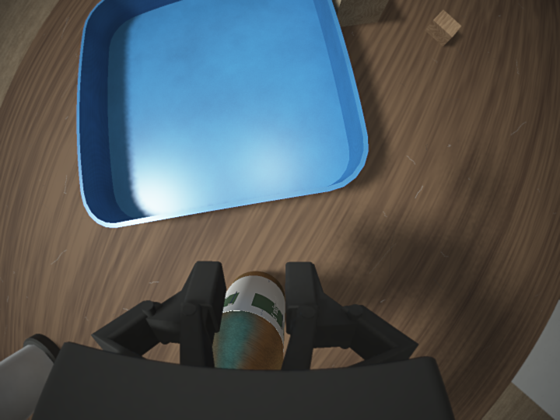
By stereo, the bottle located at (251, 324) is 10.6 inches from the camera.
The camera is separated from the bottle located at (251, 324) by 10.6 inches.
